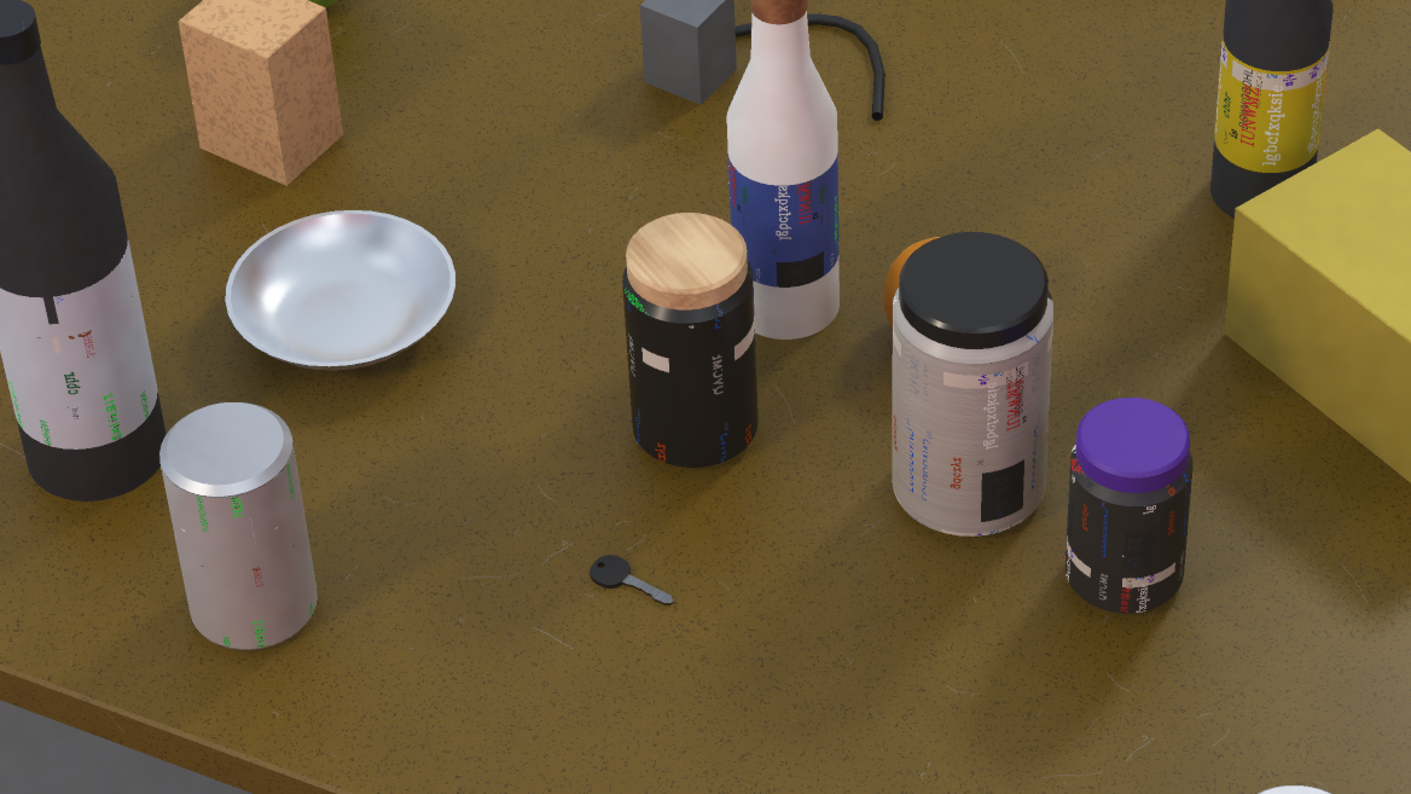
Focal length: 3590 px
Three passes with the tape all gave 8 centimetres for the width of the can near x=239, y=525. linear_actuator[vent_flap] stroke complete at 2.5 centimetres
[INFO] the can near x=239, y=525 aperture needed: 8 centimetres
